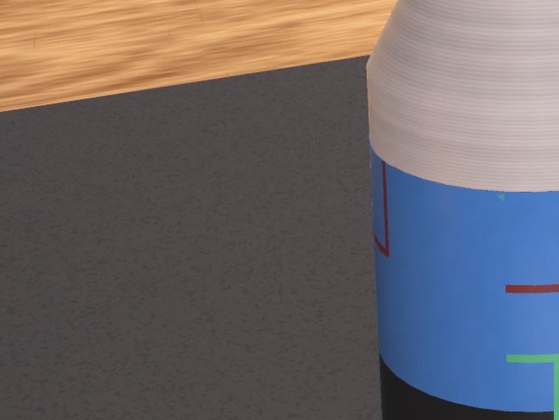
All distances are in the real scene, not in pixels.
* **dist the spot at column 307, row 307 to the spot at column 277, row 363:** 2.6 cm
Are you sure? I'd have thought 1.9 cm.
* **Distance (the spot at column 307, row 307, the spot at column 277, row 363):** 2.6 cm
